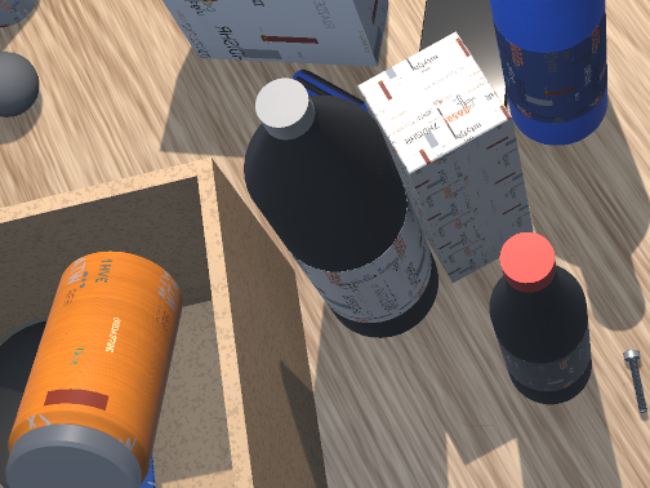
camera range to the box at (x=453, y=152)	0.75 meters
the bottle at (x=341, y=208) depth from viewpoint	0.717 meters
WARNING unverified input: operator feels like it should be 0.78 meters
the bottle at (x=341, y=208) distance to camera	0.717 meters
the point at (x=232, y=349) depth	0.724 meters
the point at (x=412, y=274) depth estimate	0.858 meters
